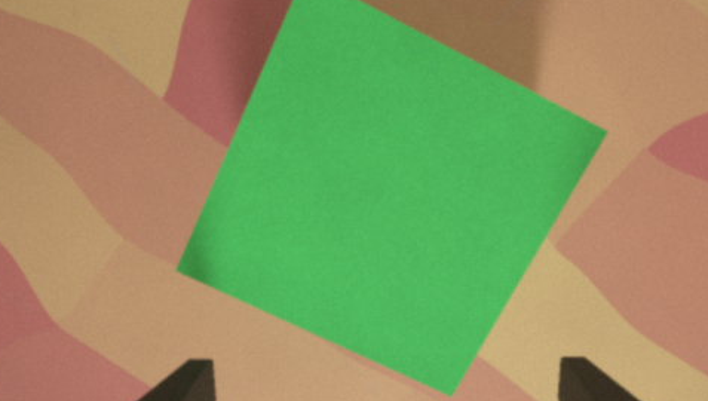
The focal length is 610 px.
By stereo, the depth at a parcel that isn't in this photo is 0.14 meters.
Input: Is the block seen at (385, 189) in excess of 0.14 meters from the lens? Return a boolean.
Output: false
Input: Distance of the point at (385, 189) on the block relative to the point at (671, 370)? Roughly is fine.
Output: approx 0.11 meters
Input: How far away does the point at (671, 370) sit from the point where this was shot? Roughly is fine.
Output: The depth is 0.16 meters.
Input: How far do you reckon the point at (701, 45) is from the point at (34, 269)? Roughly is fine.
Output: Somewhere around 0.18 meters.
